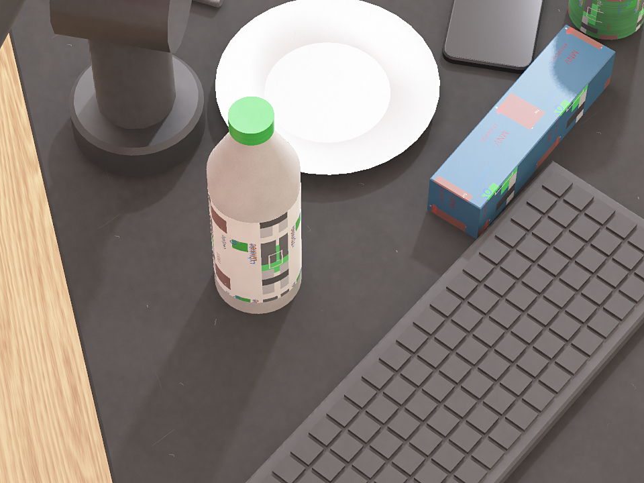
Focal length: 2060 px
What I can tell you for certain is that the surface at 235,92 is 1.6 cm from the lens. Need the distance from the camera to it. About 1.56 metres, going by the photo. Is 1.6 cm a typo?
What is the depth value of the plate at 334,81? 1.58 metres
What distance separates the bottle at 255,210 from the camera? 1.36 metres
